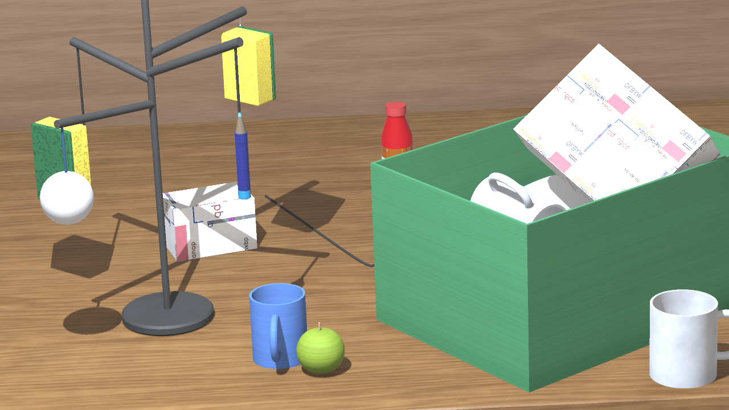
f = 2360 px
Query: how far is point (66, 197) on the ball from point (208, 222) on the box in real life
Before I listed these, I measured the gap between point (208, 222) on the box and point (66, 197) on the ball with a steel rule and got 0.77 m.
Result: 0.77 m
